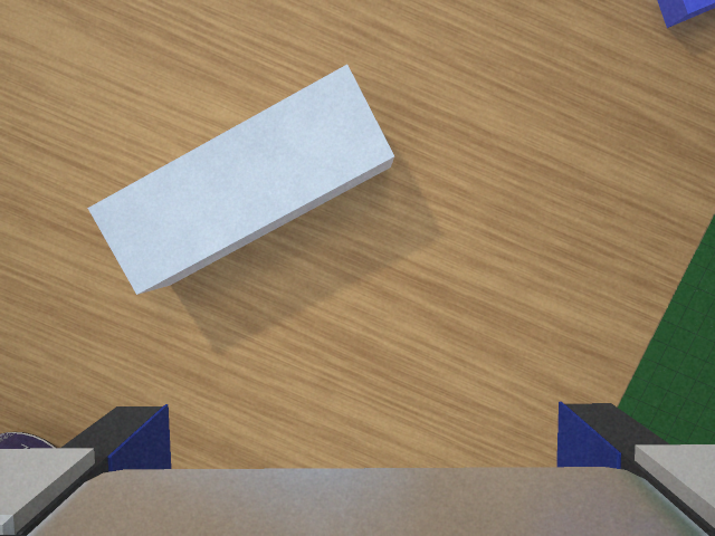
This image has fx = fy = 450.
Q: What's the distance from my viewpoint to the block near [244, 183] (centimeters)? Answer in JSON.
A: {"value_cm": 22.1}
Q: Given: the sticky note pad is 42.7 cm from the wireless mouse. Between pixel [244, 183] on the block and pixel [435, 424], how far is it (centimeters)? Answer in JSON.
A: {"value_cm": 17.7}
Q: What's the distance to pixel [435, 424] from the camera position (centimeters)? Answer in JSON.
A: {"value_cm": 26.9}
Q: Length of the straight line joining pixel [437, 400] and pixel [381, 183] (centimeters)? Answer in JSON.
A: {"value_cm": 13.3}
